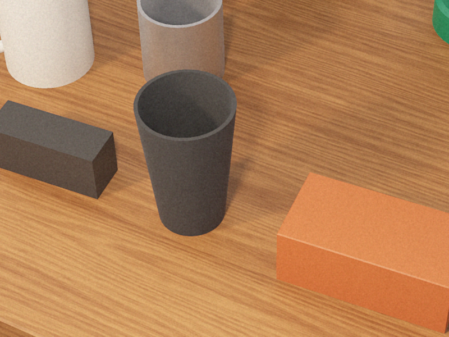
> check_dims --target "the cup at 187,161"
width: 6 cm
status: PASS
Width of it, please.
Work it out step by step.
Physical size = 6.0 cm (from the question)
No estimate is needed, so the answer is 6.0 cm.
